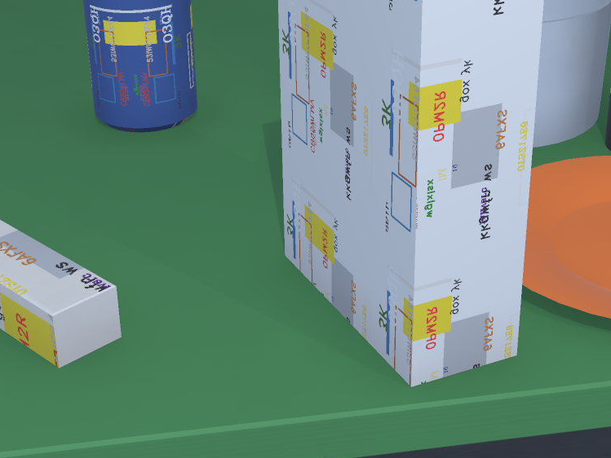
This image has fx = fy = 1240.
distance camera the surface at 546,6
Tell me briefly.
The distance from the camera to the surface at 546,6 is 0.998m.
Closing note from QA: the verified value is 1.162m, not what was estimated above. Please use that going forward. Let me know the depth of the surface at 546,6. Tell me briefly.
Seen from the camera, the surface at 546,6 lies at a depth of 1.162m.
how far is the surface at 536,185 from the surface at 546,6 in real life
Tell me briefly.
The surface at 546,6 and the surface at 536,185 are 0.278m apart.
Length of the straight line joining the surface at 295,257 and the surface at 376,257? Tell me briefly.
Taking depth into account, the surface at 295,257 and the surface at 376,257 are 0.132m apart.
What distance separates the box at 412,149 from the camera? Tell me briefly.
The range from the camera to the box at 412,149 is 0.677m.
